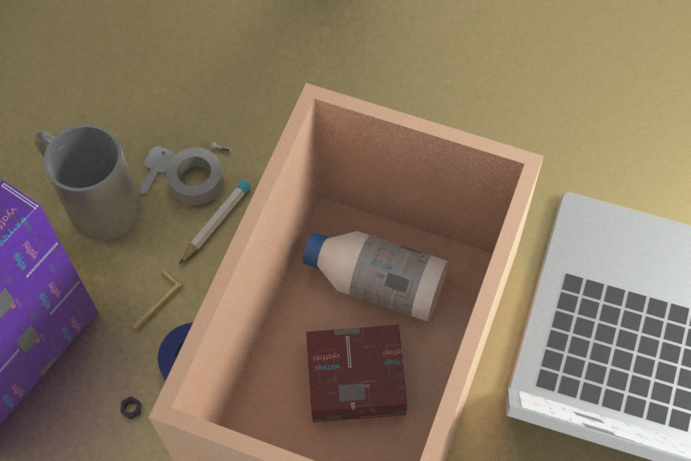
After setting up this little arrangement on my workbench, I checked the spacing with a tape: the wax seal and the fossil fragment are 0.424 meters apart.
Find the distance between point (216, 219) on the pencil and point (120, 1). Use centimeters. 28.6 cm.
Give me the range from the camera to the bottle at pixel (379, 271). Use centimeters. 95.8 cm.
